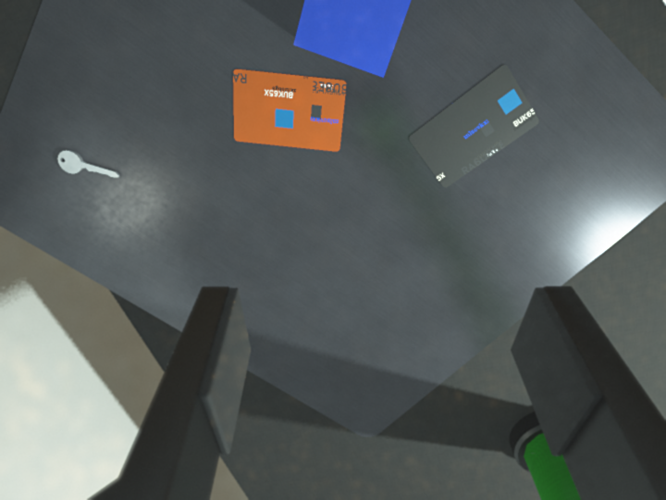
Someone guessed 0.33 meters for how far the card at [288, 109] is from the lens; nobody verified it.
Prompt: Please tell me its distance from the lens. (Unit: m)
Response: 0.326 m

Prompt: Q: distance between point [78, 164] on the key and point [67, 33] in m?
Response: 0.099 m

